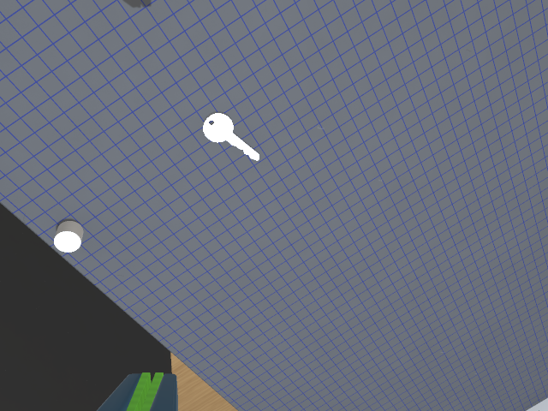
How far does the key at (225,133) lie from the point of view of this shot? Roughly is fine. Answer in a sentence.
The key at (225,133) is at a depth of 36 cm.
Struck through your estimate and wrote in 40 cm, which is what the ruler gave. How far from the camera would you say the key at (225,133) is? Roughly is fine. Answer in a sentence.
The key at (225,133) is at a depth of 40 cm.
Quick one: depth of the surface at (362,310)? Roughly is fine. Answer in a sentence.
The camera depth at the surface at (362,310) is 55 cm.
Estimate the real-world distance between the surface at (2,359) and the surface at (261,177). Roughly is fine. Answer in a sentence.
The direct distance between the surface at (2,359) and the surface at (261,177) works out to 65 cm.
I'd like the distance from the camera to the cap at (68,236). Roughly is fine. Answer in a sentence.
Along the camera's viewing axis, the cap at (68,236) is 39 cm out.
